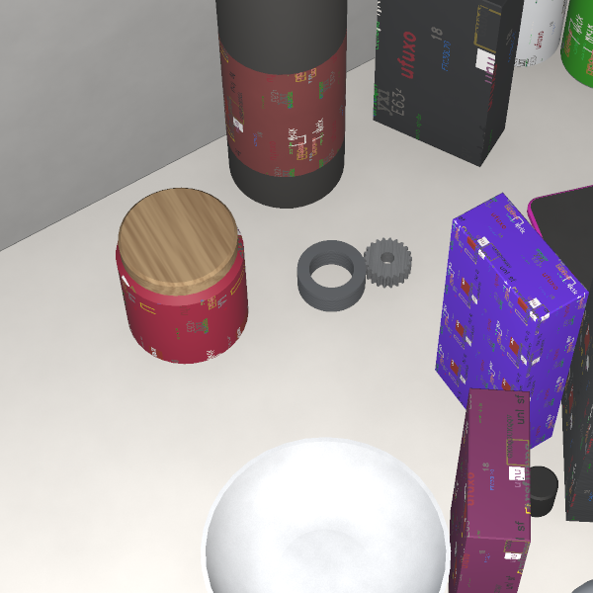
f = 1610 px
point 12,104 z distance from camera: 144.9 cm
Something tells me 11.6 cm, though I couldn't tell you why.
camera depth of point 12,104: 144.9 cm
